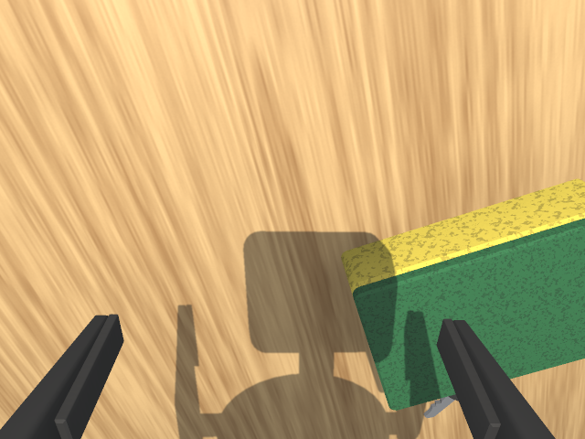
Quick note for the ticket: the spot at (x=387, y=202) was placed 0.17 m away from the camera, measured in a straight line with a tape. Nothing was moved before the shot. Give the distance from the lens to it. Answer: 0.17 m.
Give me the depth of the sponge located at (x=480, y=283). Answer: About 0.152 m.
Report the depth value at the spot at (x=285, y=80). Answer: About 0.146 m.
